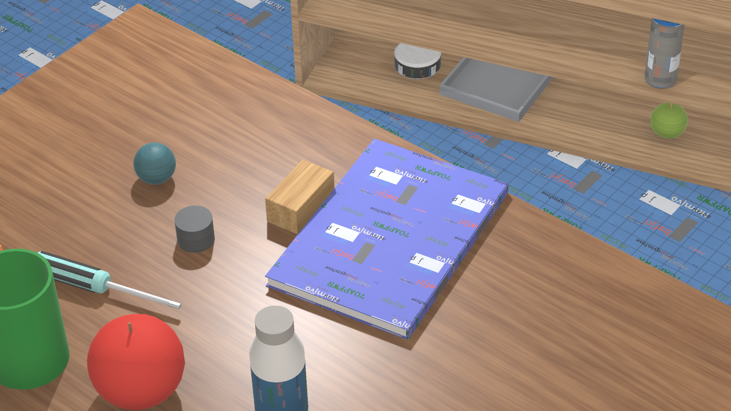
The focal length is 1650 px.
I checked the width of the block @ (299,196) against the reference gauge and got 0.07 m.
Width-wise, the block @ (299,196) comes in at 0.07 m.
